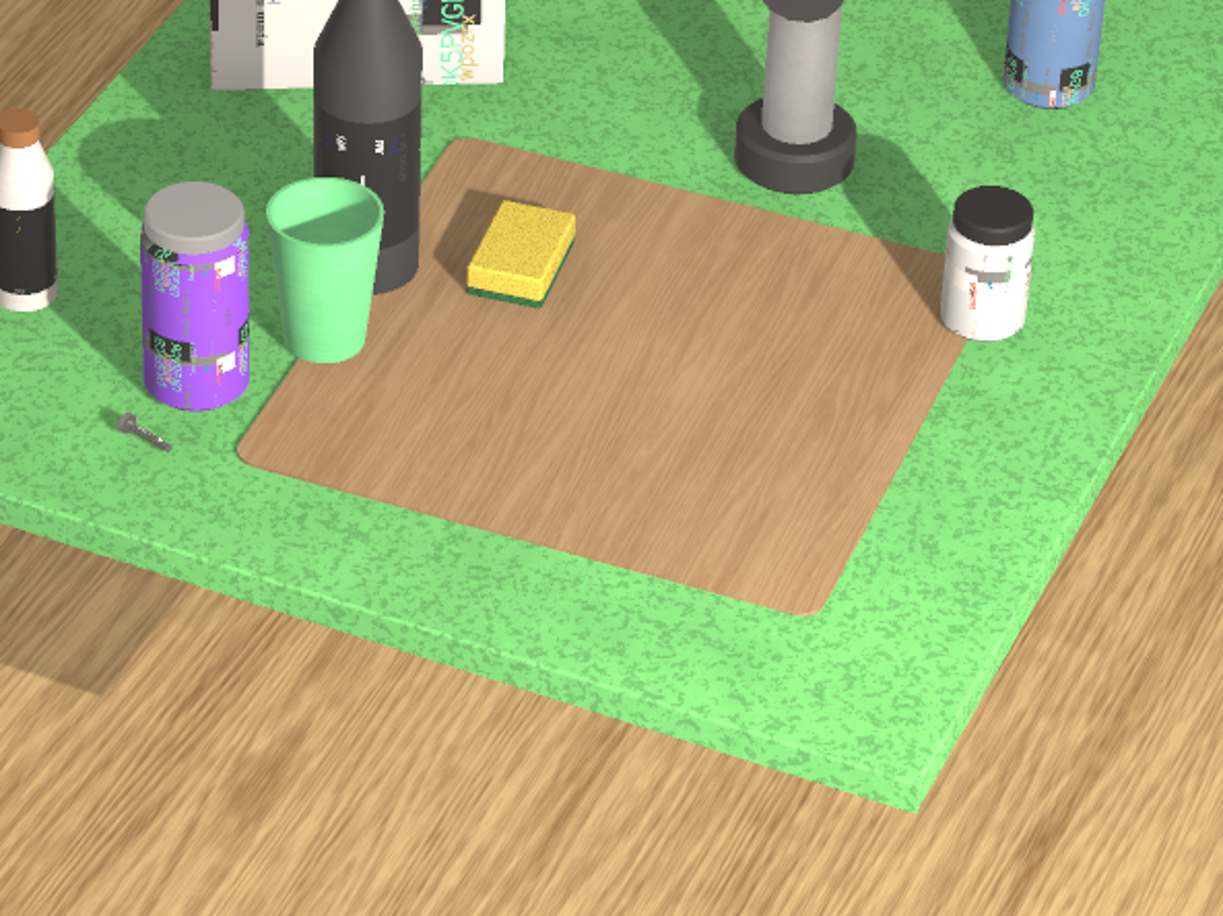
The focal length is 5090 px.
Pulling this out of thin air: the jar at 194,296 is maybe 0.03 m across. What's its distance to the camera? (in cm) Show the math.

Actual size ≈ 7.2 cm
Opposite edges: (143, 296), (248, 296)
Size in the image = 248 − 143 = 105 px
Distance = focal length × actual size / size in the image = 5090 × 7.2 / 105 = 349.0 cm
